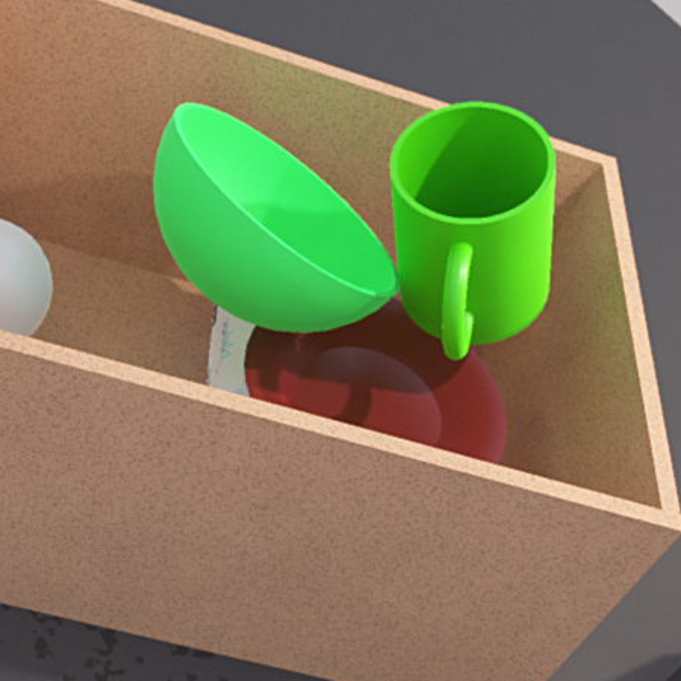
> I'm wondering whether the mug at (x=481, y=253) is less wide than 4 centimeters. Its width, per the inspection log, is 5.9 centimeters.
No
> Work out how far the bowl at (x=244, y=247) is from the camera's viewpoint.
55.5 centimeters
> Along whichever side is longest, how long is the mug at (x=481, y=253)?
9.5 centimeters
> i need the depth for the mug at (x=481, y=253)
56.5 centimeters
